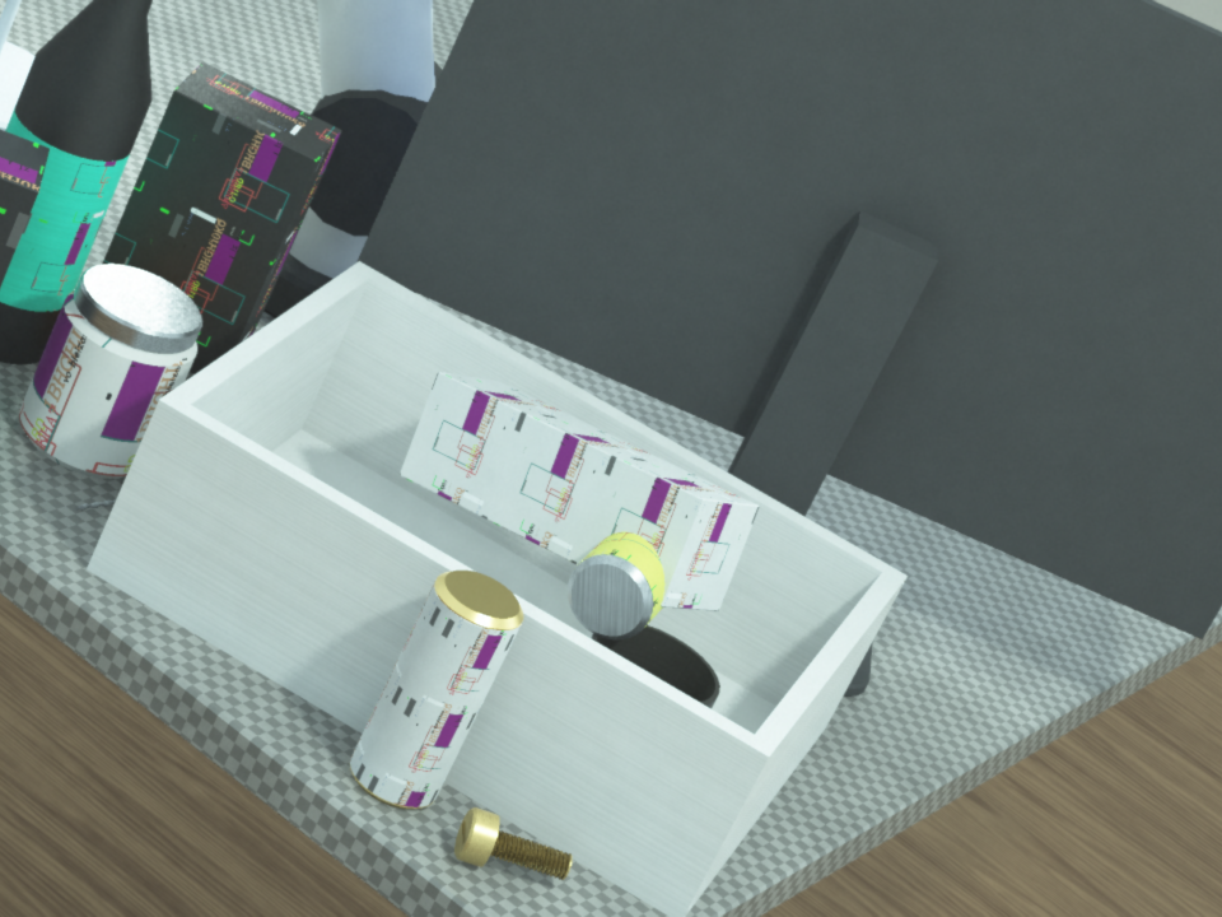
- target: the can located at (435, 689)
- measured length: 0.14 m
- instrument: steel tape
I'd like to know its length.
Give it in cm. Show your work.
Physical span: about 14.0 cm (your figure)
No estimate is needed, so the answer is 14.0 cm.
